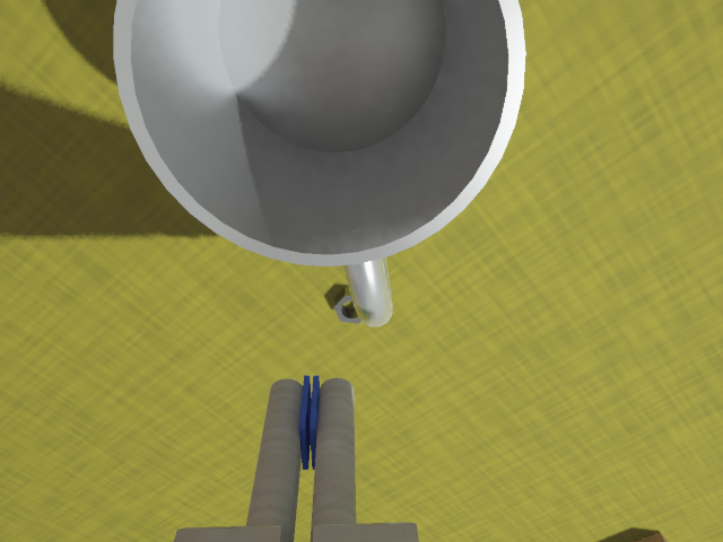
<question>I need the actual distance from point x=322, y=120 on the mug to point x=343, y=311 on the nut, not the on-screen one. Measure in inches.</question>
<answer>~3 inches</answer>
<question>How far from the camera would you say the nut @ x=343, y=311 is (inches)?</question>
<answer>Maybe 8.2 inches.</answer>
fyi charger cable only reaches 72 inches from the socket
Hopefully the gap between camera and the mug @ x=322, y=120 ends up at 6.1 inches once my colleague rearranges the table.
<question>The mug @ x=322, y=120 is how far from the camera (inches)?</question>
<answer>Roughly 6.7 inches.</answer>
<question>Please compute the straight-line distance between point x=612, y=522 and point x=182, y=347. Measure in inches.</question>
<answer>Roughly 10.1 inches.</answer>
